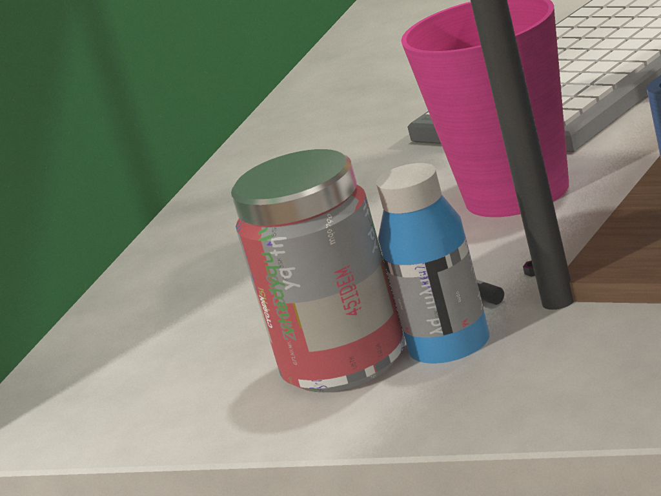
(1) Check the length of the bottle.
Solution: About 10cm
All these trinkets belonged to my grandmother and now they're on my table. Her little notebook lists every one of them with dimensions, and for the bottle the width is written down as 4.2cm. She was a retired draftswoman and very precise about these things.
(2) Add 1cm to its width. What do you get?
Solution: 5.2cm
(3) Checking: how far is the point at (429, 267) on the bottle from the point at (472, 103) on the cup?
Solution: About 16.1cm
